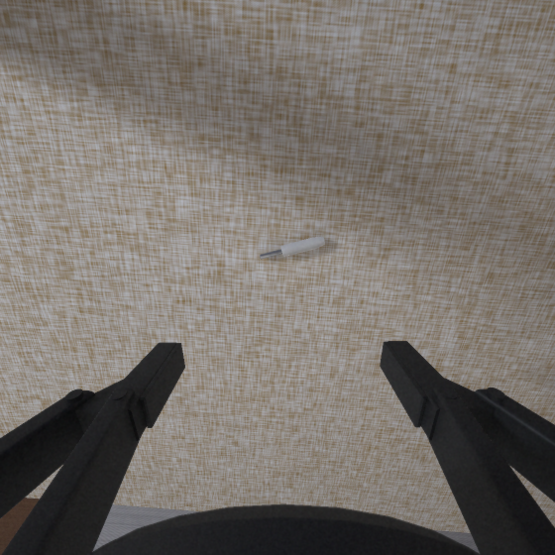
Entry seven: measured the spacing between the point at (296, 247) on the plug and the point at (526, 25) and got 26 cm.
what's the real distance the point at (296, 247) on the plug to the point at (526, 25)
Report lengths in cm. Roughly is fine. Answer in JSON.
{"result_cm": 26}

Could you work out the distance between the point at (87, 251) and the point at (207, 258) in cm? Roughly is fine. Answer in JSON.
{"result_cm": 14}

